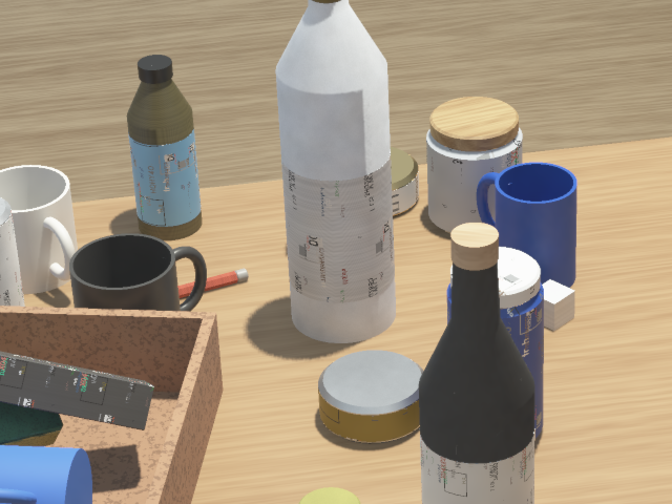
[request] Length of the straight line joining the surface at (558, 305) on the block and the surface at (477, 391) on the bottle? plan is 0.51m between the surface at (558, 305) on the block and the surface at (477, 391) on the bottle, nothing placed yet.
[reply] about 0.42m
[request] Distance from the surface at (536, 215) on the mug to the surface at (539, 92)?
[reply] about 1.94m
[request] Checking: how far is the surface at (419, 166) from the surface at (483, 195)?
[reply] about 0.17m
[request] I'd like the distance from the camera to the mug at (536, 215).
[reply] about 1.83m
